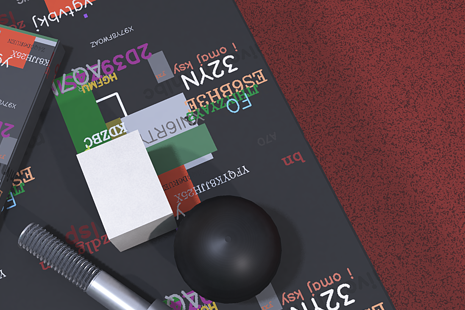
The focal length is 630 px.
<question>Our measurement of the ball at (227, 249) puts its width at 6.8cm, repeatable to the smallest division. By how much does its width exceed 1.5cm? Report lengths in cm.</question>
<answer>5.3cm.</answer>
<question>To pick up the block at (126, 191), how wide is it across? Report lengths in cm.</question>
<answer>4.5cm.</answer>
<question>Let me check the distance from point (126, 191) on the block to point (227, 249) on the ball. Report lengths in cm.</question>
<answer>8.1cm.</answer>
